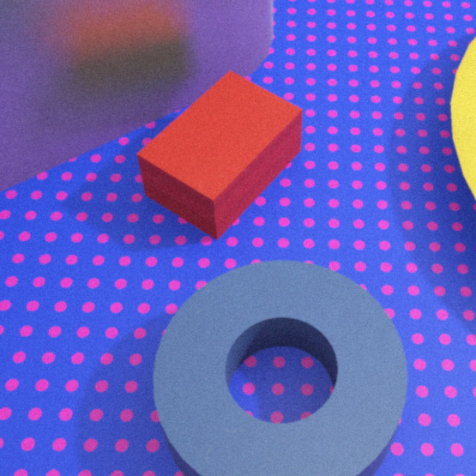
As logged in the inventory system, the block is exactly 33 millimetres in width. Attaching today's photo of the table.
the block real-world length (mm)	46
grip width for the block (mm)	33
